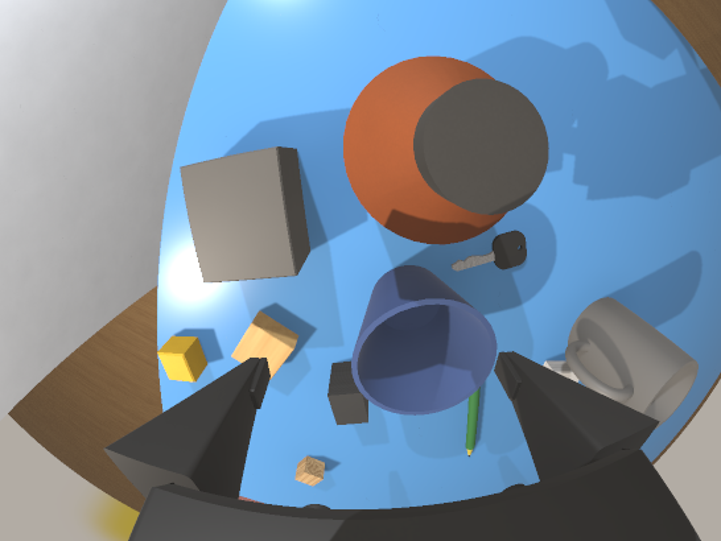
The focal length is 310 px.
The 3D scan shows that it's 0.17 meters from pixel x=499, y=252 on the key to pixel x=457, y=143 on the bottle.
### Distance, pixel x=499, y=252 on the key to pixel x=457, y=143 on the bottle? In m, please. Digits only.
0.17

